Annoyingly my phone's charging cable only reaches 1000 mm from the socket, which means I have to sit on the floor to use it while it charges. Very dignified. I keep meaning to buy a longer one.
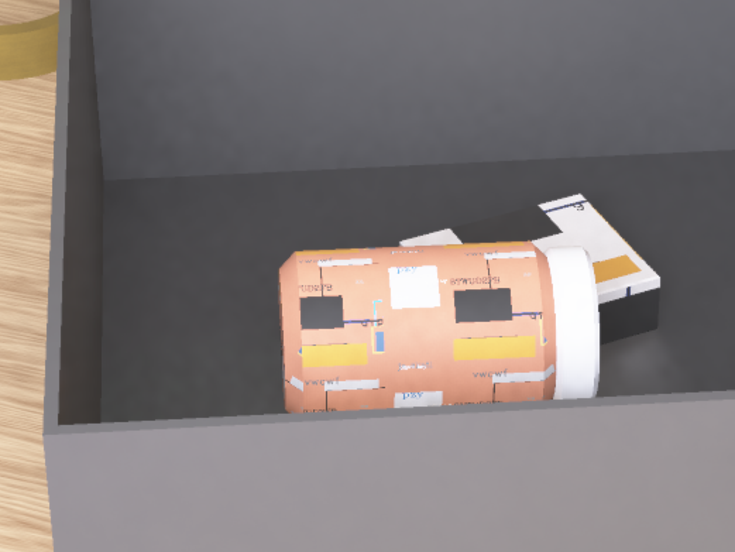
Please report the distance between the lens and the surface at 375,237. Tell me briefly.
The depth is 1202 mm.
